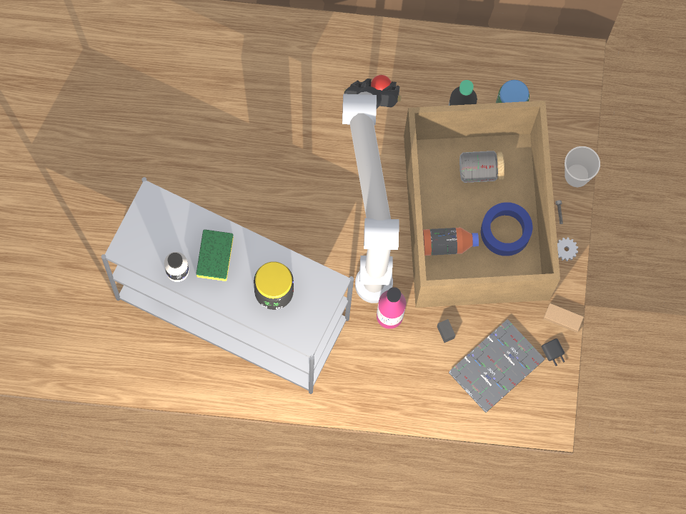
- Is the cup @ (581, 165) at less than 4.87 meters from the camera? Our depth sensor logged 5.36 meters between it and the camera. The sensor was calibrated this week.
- No.
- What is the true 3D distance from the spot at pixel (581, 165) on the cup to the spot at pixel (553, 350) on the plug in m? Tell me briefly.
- I get 0.44 meters.
